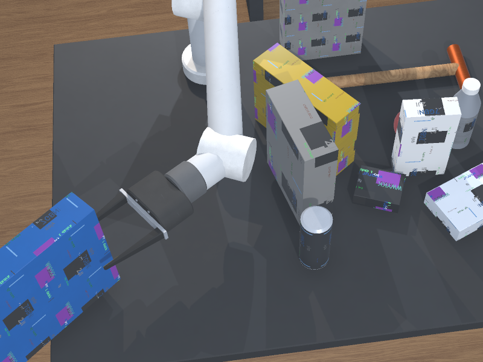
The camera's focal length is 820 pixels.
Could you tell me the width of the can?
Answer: The width across the can works out to 0.05 m.
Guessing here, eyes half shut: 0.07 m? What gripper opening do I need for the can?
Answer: Measured across, the can comes to 0.05 m.
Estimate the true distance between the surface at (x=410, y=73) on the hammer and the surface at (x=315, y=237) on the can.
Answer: From the surface at (x=410, y=73) on the hammer to the surface at (x=315, y=237) on the can it is 0.49 m.
